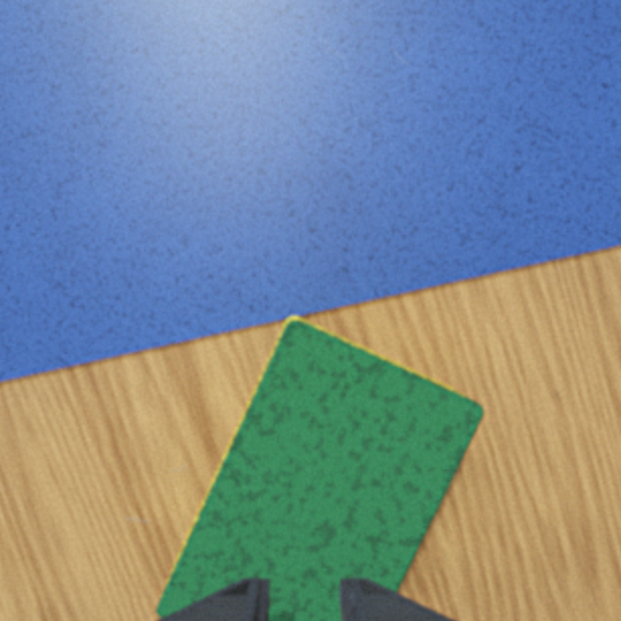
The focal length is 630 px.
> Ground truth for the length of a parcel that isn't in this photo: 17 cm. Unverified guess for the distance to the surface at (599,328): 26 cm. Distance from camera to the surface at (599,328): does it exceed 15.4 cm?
yes
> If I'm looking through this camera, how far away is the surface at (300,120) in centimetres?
21 cm
